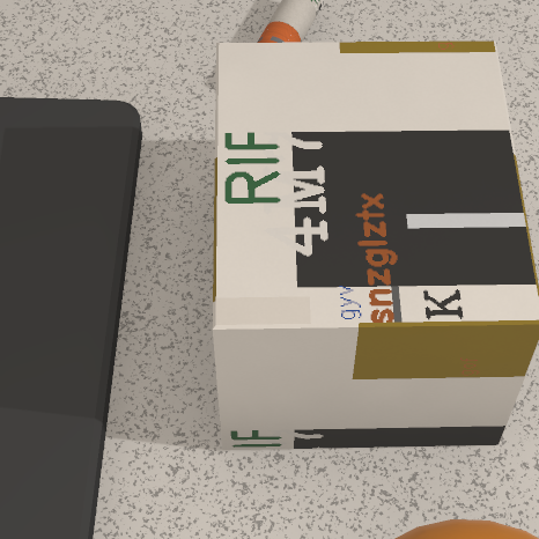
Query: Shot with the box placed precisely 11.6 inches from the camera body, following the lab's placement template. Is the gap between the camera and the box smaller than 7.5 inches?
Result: No.
